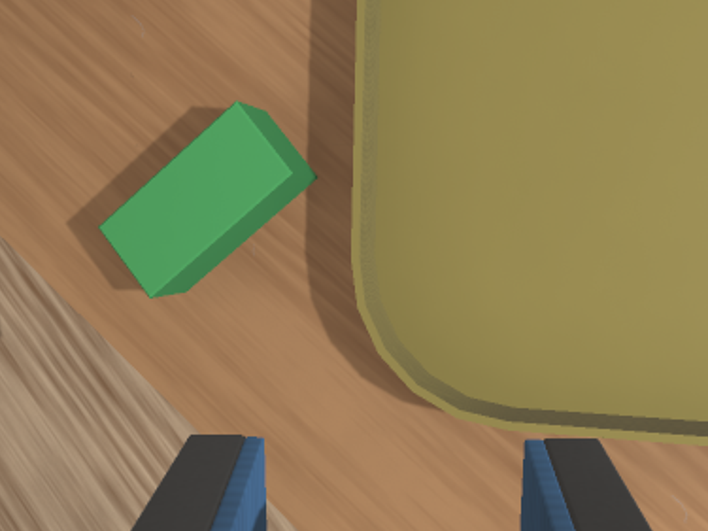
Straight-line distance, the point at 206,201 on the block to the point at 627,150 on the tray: 157 millimetres.
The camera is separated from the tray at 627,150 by 293 millimetres.
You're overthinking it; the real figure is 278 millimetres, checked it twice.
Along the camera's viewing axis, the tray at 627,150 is 278 millimetres out.
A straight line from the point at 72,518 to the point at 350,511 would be 119 millimetres long.
